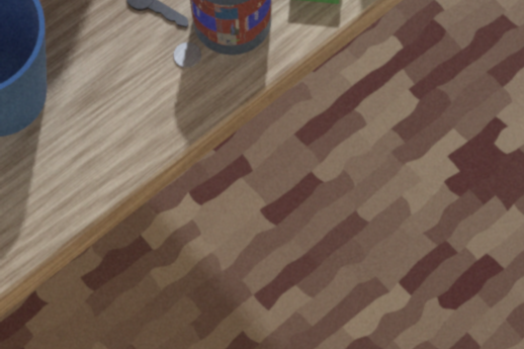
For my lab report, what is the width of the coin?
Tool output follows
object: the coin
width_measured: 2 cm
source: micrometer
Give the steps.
Real span ≈ 2.0 cm (as stated)
There's nothing to calculate: the width is 2.0 cm.
